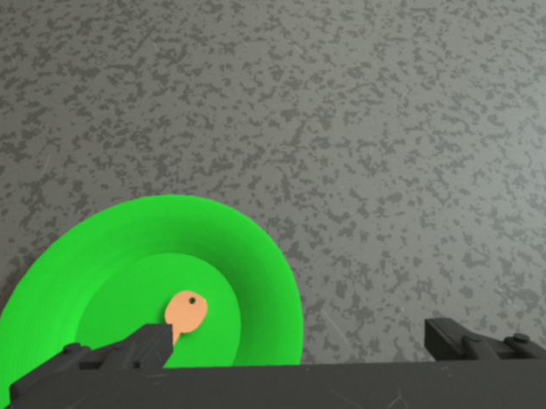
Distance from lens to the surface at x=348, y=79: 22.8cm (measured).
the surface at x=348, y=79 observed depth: 22.8cm
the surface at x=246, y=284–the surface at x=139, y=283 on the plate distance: 5.2cm
